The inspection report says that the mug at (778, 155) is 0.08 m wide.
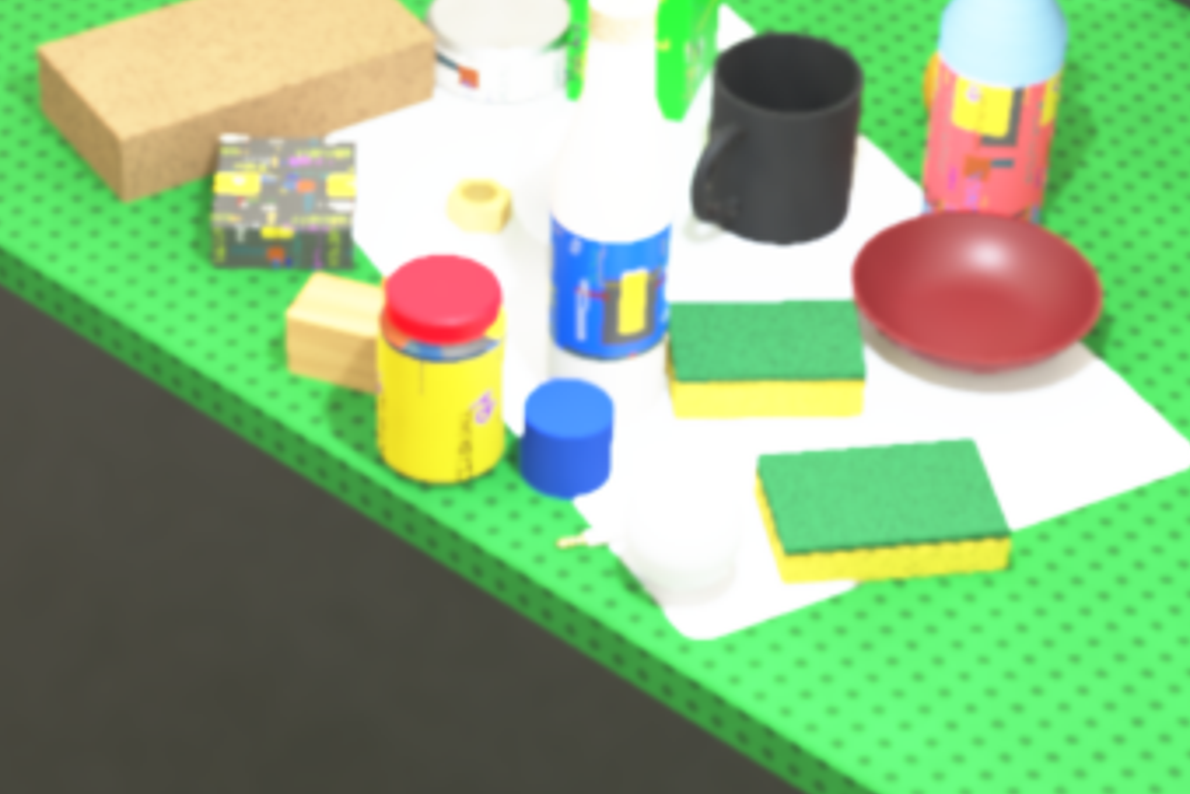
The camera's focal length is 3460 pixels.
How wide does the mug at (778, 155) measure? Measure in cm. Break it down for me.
Physical size ≈ 8.0 cm (given)
So the width is 8.0 cm.
